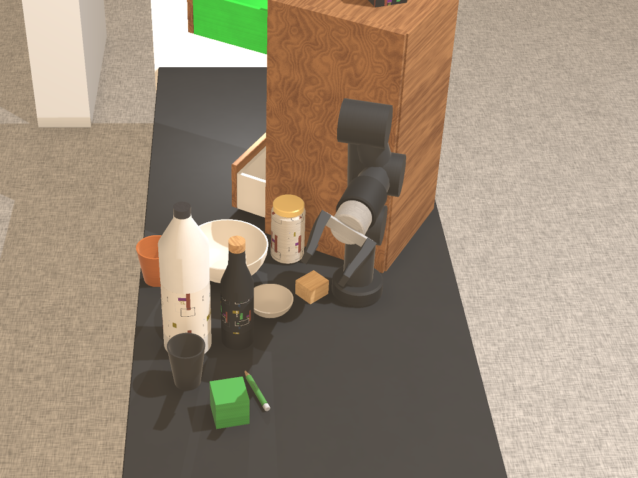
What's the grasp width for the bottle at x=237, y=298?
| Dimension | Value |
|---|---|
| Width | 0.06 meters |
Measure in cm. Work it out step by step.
Actual span ≈ 6.0 cm, as given
There's nothing to calculate: the width is 6.0 cm.
